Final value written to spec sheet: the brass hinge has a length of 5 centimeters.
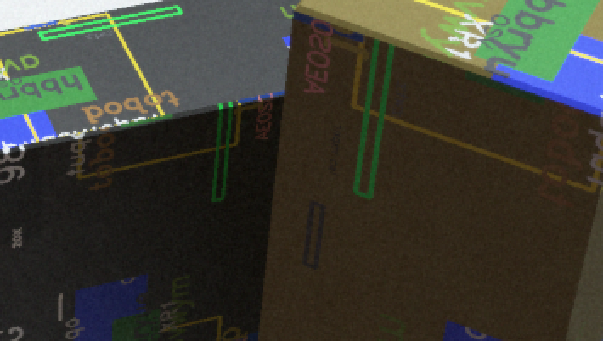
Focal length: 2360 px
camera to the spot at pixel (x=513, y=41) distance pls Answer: approximately 38 centimeters
